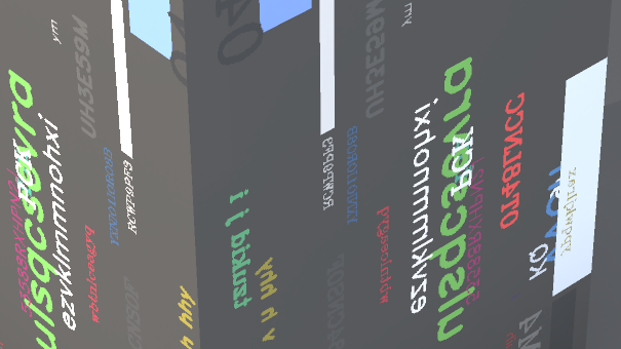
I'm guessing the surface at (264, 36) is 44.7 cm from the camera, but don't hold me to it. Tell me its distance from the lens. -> Approx. 35 cm.
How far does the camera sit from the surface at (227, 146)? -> Approx. 35.6 cm.
